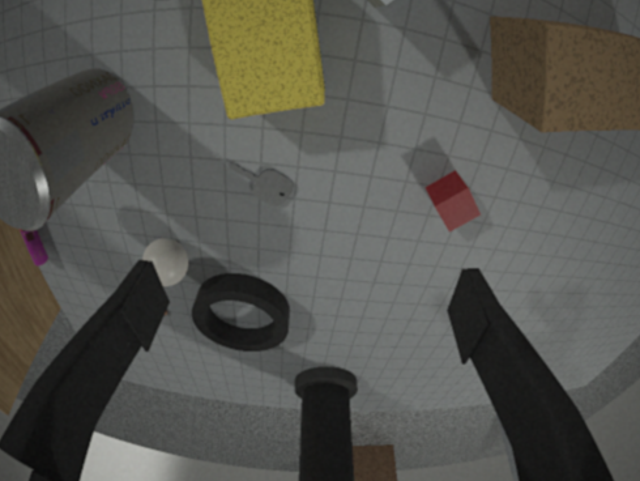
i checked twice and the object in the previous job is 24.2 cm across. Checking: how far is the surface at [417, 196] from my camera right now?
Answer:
Approximately 25.3 cm
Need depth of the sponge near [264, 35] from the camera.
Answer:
Approximately 14.6 cm
